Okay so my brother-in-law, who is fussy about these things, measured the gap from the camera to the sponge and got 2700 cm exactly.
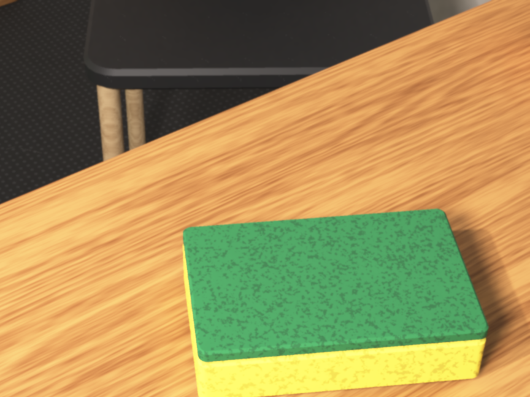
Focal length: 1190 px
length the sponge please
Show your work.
2700 cm can't be right, so I'll go by the picture.
Depth ~ 46.2 cm
Opposite edges: (188, 314), (474, 290)
Size in pixels = sqrt((474 - 188)**2 + (314 - 290)**2) = 287 px
True size = depth * size in pixels / focal length = 46.2 * 287 / 1190 = 11.1 cm
